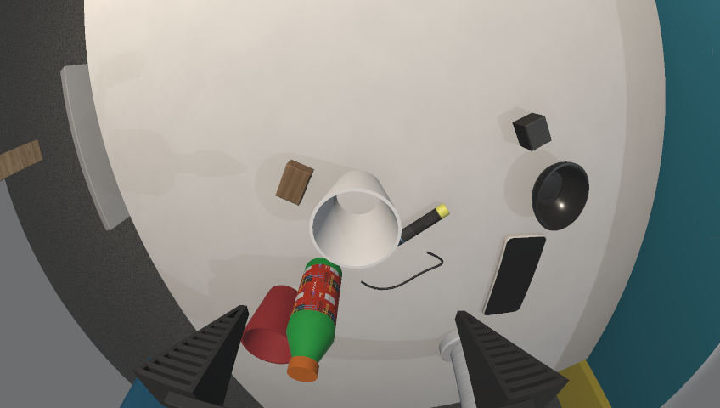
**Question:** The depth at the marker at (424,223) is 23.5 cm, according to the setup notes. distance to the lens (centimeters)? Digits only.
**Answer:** 23.5

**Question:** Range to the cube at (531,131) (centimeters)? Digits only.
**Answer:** 18.6

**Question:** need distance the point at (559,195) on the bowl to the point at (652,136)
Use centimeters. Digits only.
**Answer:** 18.5

